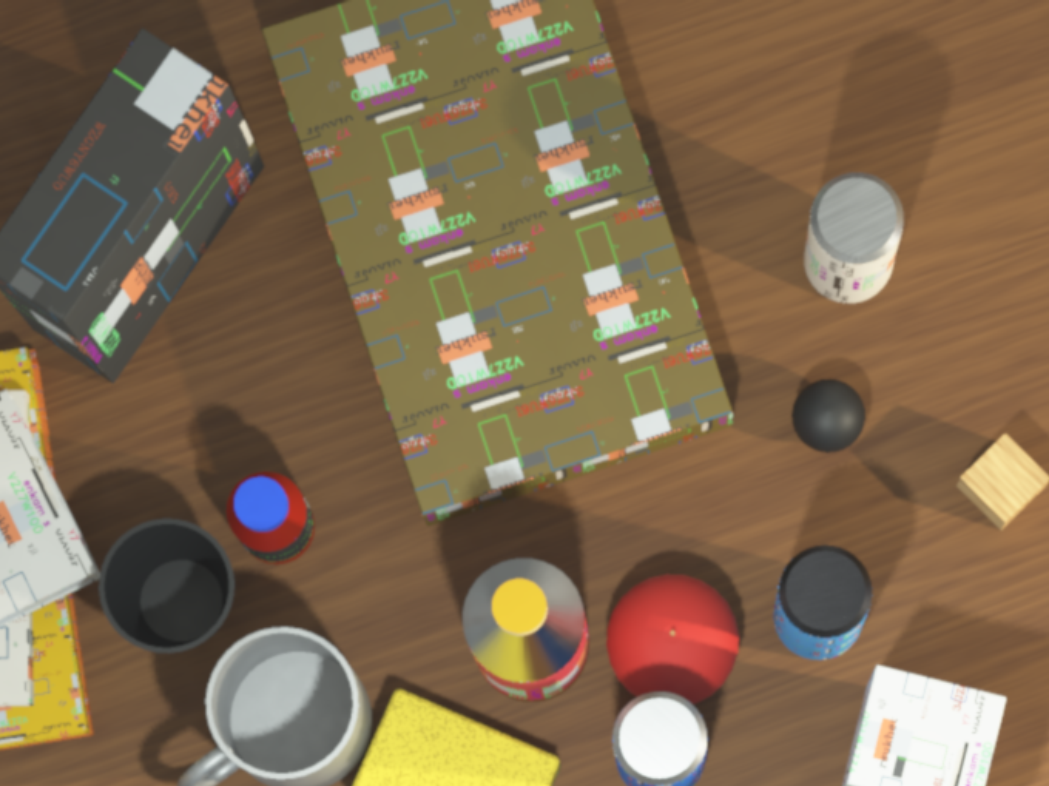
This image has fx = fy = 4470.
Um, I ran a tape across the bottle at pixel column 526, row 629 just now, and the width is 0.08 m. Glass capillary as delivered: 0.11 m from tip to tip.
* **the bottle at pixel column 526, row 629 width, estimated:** 0.08 m
